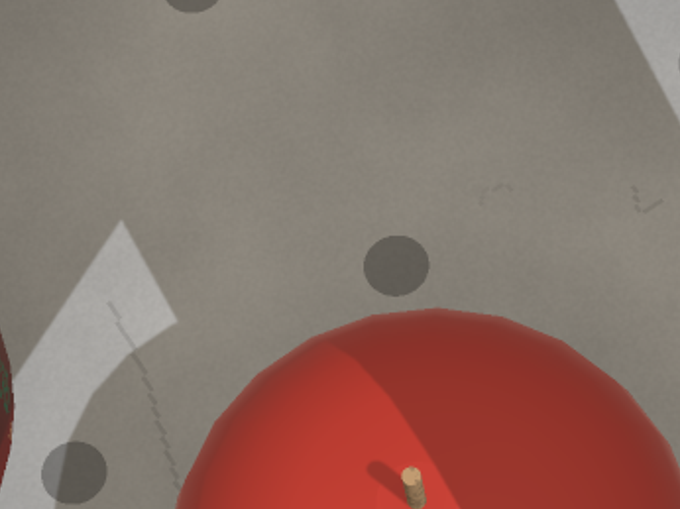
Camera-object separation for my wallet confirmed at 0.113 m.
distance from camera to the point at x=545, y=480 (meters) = 0.507
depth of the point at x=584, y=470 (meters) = 0.51
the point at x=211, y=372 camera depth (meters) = 0.587
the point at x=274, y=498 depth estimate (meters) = 0.51
